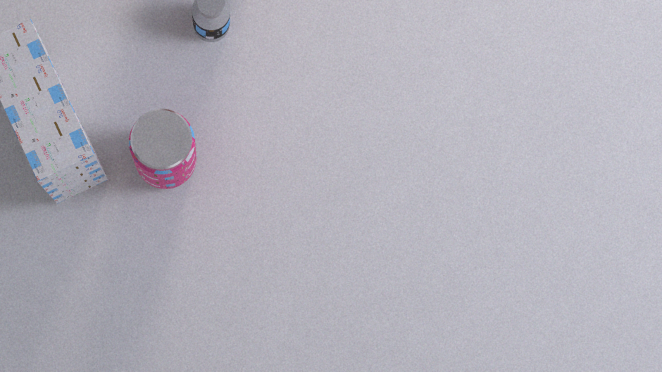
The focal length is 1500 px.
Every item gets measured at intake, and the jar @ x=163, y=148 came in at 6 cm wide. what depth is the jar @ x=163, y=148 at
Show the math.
True size: about 6.0 cm, as given
Endpoints: (133, 158), (195, 138)
Size in pixels = sqrt((195 - 133)^2 + (158 - 138)^2) = 65 px
Distance from the camera = focal length * true size / size in pixels = 1500 * 6.0 / 65 = 138.5 cm
